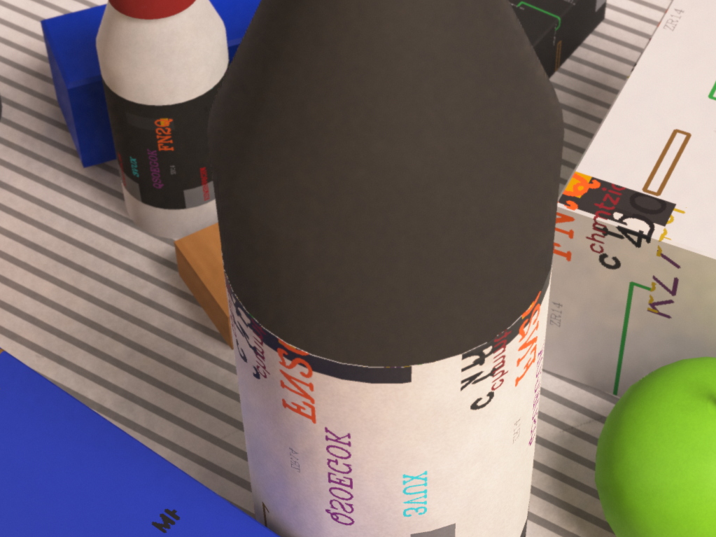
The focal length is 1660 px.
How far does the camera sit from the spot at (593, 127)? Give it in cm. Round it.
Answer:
62 centimetres.
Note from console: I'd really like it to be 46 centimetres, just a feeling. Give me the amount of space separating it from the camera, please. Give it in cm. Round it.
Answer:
62 centimetres.
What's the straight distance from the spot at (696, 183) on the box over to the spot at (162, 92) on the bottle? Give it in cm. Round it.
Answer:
17 centimetres.
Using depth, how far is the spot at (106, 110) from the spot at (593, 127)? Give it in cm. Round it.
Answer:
18 centimetres.
